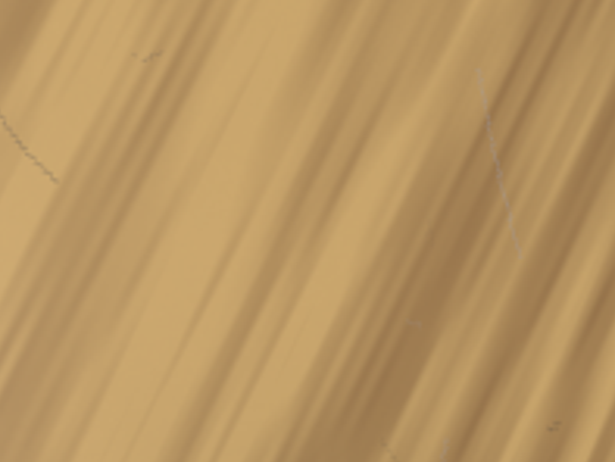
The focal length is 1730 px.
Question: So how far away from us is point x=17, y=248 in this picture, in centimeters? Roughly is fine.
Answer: 20 centimetres

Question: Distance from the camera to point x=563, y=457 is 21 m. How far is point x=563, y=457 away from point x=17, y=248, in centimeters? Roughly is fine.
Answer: 7 centimetres

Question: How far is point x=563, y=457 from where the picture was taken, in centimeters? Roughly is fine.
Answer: About 21 centimetres, going by the photo. Is 21 m a typo?

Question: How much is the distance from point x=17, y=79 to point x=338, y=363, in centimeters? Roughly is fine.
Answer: 5 centimetres

